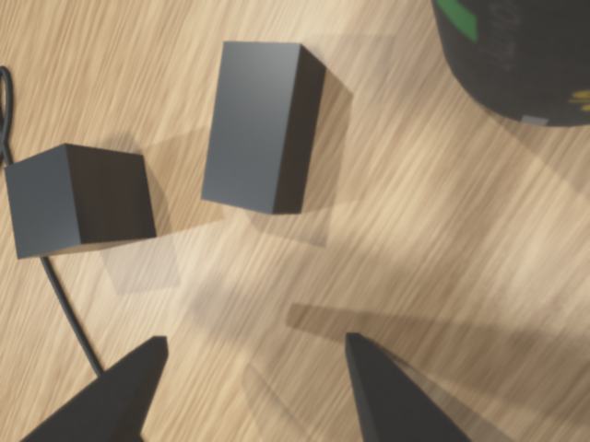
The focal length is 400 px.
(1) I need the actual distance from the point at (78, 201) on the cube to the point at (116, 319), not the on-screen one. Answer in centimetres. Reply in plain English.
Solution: I get 7.4 cm.
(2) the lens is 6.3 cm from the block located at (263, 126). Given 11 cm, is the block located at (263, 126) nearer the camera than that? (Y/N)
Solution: Y
